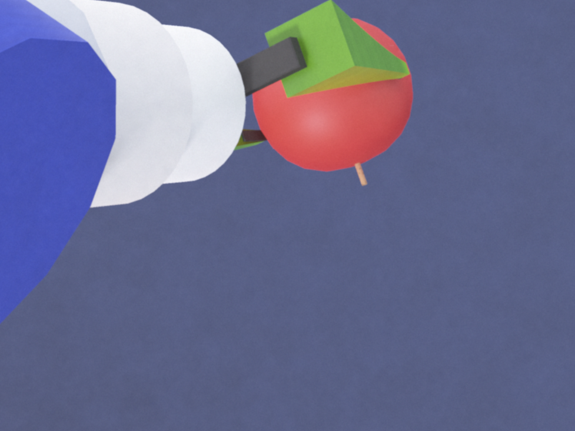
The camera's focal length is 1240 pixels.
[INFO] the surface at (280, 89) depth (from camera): 53.4 cm
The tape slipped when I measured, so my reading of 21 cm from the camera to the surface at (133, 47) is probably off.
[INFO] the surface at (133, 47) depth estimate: 38.2 cm
